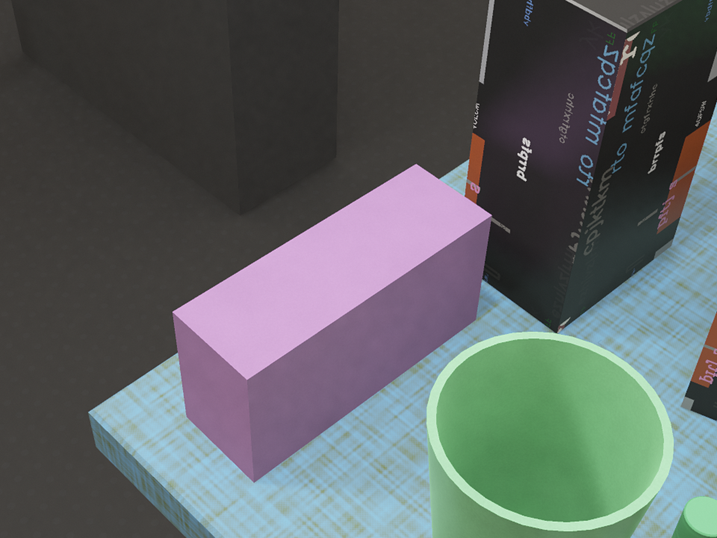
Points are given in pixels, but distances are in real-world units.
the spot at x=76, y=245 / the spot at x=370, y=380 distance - 126 cm
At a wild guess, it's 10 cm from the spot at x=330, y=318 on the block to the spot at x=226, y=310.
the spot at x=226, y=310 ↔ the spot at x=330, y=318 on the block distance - 4 cm
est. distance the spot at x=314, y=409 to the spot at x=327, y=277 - 6 cm
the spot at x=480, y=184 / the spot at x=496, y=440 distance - 15 cm
